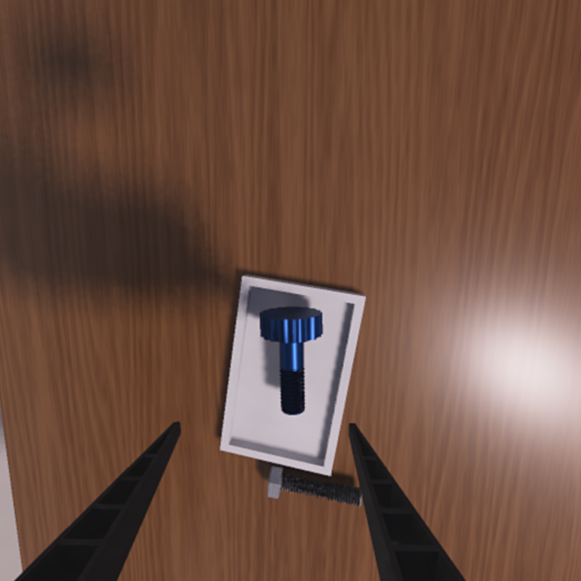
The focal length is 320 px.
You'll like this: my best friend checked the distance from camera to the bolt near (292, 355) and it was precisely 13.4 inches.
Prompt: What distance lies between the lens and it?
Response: 13.4 inches

